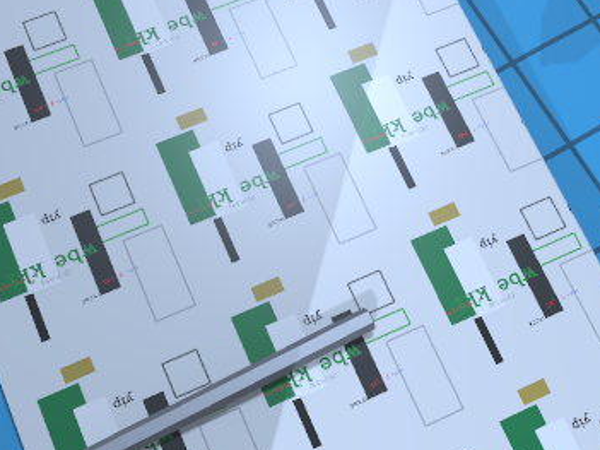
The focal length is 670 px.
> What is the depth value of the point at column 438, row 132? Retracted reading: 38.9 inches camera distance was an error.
Approx. 7.6 inches.
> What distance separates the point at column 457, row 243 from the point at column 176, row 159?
Approx. 3.2 inches.
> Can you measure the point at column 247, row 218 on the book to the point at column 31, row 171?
Approx. 2.4 inches.
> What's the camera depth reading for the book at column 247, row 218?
Approx. 7.2 inches.
